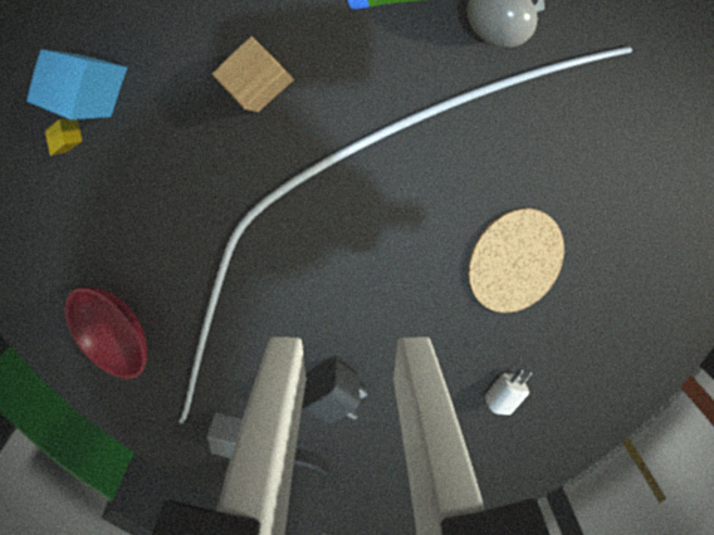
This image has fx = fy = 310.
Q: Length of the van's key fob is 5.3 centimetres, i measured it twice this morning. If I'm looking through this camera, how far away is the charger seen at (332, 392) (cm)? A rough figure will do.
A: 21 centimetres
